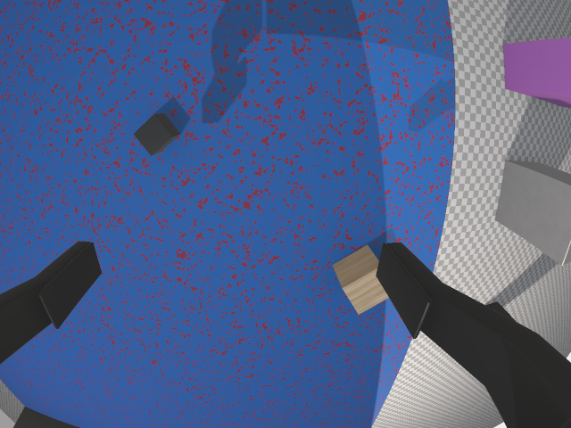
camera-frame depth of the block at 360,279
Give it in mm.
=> 175 mm
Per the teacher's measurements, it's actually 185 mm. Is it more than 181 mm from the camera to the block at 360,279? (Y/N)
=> Y
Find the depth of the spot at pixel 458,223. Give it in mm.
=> 1131 mm
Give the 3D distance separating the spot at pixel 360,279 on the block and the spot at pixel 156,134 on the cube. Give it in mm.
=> 165 mm
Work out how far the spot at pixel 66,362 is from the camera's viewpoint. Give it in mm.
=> 251 mm
